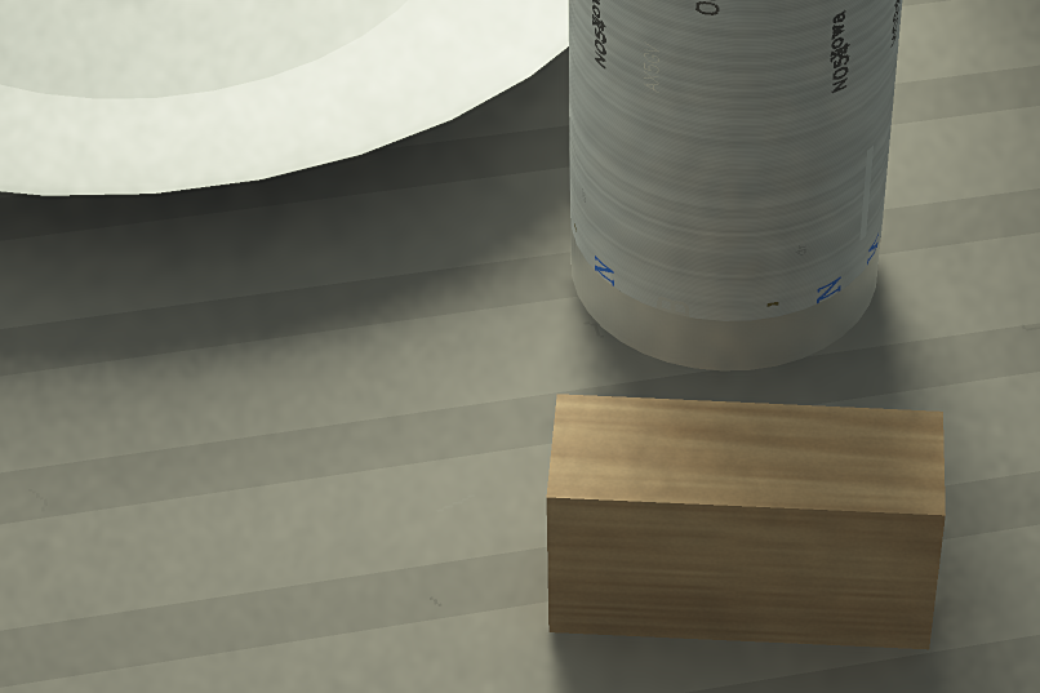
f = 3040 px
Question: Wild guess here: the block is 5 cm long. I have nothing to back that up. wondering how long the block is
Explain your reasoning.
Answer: Distance from the camera ≈ 58.8 cm
Edges: (547, 512), (942, 530)
Apparent size = √((942 - 547)² + (530 - 512)²) = 395 px
True size = distance from the camera × apparent size / focal length = 58.8 × 395 / 3040 = 7.6 cm
